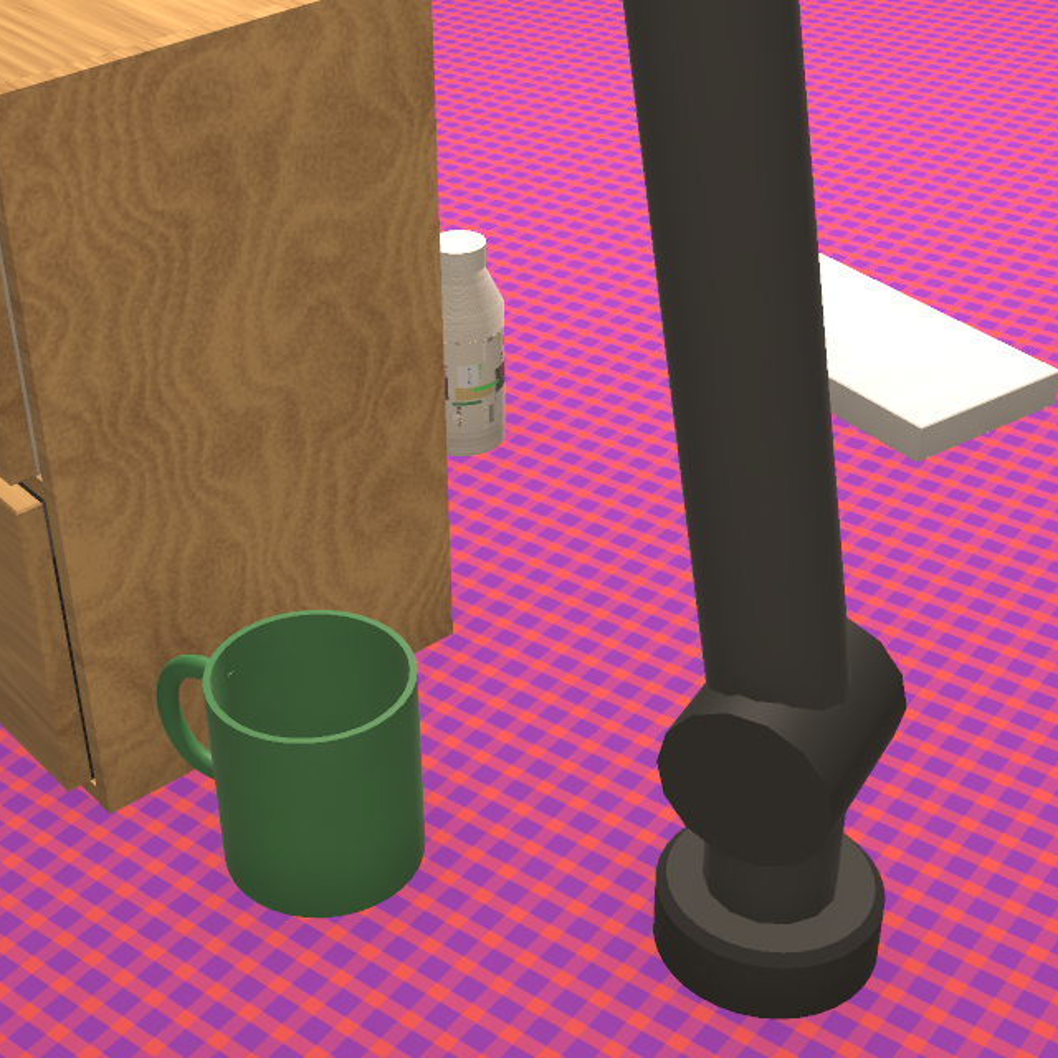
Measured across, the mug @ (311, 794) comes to 8.9 cm.
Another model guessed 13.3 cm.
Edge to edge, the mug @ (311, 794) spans 8.9 cm.
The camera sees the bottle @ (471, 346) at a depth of 100.1 cm.
